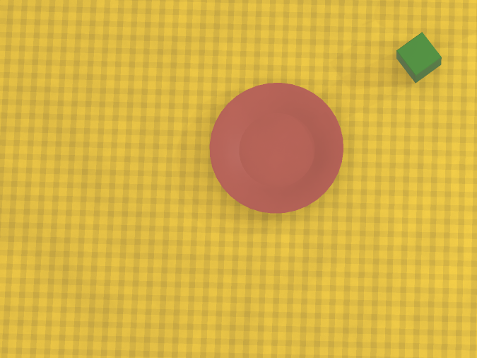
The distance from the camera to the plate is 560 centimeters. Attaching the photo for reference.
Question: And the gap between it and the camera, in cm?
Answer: 560 centimeters

